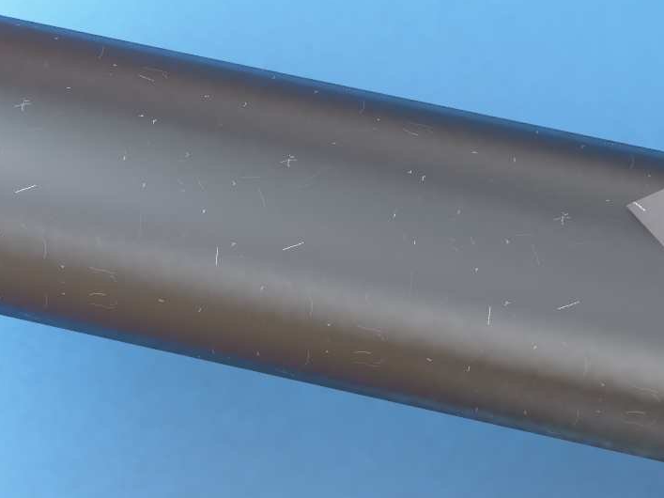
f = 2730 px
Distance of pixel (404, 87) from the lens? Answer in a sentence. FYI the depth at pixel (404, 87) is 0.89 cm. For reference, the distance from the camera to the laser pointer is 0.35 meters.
About 0.888 meters, going by the photo. Is 0.89 cm a typo?
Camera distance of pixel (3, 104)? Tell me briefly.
0.582 meters or so.
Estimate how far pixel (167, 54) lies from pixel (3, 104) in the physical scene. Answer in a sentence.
My estimate is 0.041 meters.
